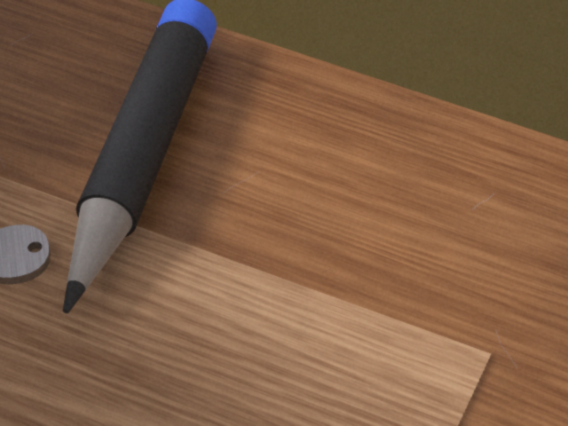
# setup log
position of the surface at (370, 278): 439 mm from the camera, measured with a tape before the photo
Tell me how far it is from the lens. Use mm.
439 mm.
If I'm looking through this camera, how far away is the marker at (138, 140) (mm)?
453 mm.
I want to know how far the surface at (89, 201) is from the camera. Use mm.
438 mm.
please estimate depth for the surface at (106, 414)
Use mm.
404 mm.
